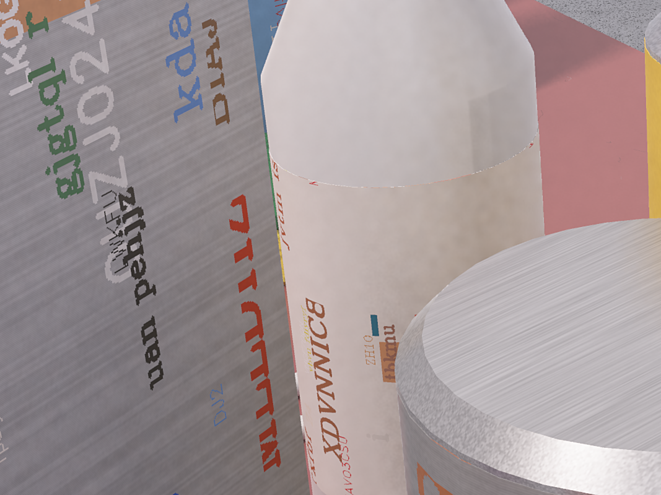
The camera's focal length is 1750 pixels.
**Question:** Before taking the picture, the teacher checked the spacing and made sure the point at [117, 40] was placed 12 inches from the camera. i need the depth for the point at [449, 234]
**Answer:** Depth: 16.6 inches.

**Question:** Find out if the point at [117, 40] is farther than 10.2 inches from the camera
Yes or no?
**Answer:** yes

